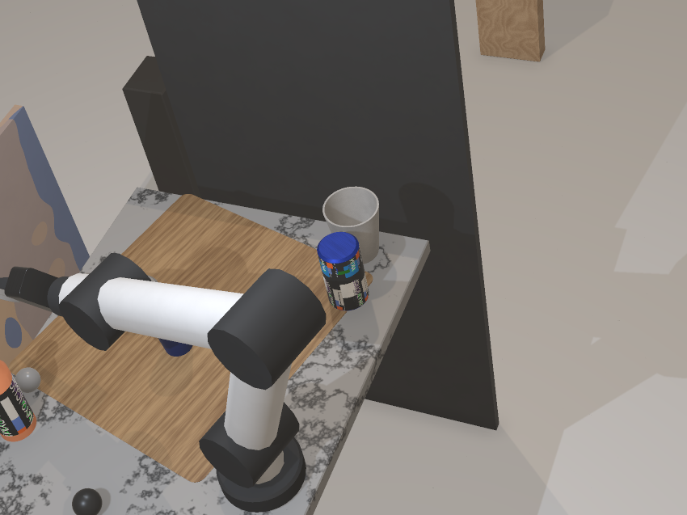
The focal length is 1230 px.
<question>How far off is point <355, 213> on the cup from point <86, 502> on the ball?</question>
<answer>About 0.64 m.</answer>
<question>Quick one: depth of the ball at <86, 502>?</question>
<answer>About 1.74 m.</answer>
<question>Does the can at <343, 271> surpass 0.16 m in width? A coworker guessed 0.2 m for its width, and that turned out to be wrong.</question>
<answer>Nope.</answer>
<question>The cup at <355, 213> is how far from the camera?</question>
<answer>About 2.03 m.</answer>
